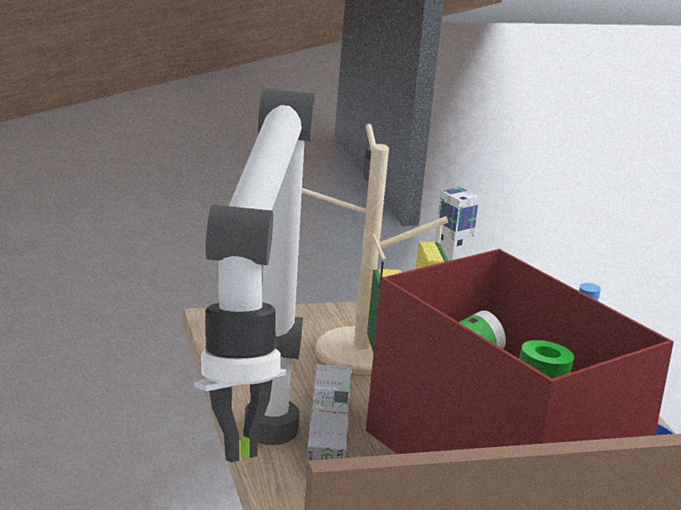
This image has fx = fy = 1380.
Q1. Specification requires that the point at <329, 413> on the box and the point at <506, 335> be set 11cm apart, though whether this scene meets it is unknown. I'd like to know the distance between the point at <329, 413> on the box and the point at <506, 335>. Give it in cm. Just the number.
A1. 27

